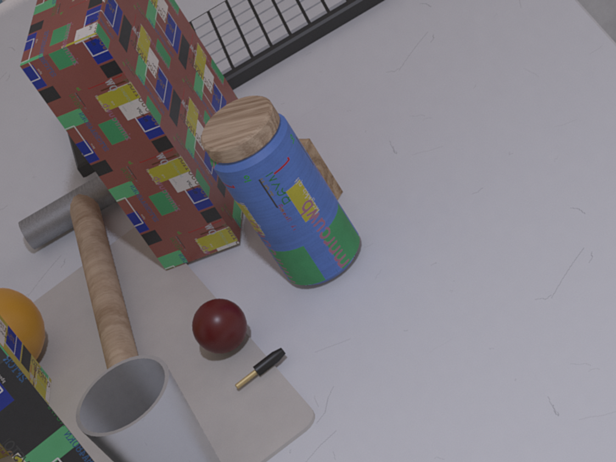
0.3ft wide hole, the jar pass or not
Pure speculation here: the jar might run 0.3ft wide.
yes
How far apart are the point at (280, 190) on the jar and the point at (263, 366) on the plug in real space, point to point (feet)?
about 0.4ft
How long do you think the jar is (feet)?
about 0.5ft
